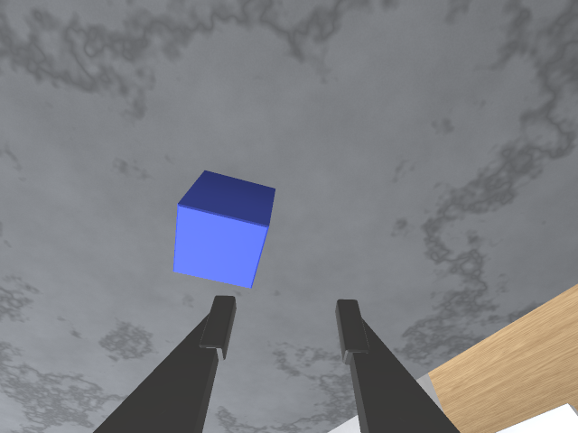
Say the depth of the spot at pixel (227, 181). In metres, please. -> 0.194 m or so.
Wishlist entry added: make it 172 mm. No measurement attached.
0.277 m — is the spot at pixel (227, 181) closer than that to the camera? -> yes
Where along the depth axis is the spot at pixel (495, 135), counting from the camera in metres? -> Close to 0.182 m.
